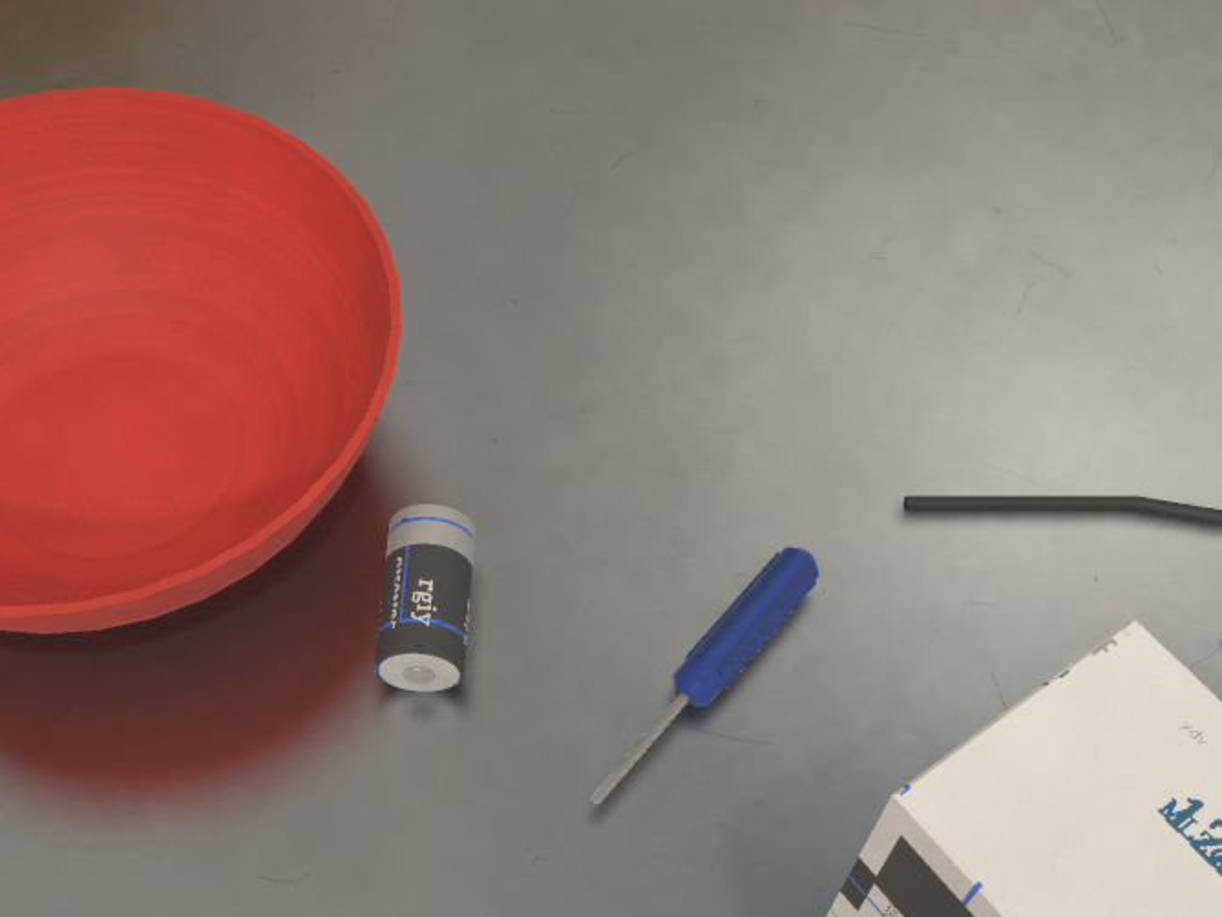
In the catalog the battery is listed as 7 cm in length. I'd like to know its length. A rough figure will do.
7 cm

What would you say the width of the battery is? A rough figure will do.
3 cm

